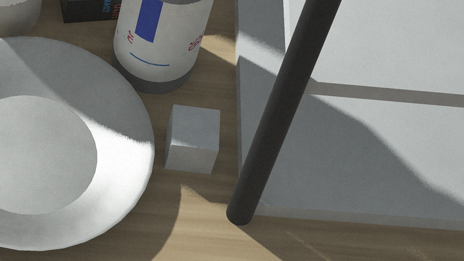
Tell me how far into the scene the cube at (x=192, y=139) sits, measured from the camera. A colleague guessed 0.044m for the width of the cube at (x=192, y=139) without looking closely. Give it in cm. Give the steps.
Physical span ≈ 3.5 cm
Edges: (166, 136), (218, 142)
Span in the image = √((218 - 166)² + (142 - 136)²) = 52 px
Focal length ≈ 1600 px
Depth = focal length × physical span / span in the image = 1600 × 3.5 / 52 = 107.7 cm
